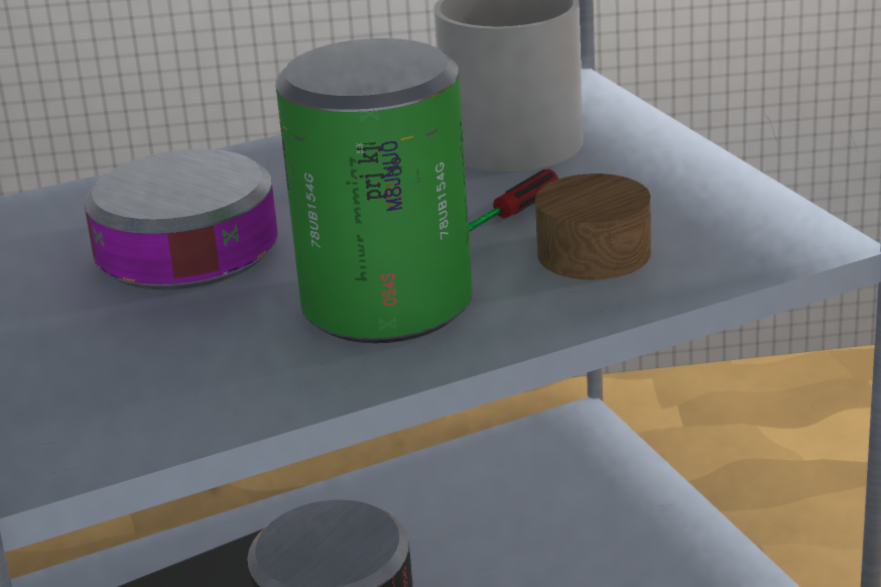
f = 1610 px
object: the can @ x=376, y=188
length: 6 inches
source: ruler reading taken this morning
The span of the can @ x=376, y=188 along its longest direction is 6 inches.
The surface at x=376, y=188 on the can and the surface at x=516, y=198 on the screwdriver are 7 inches apart.
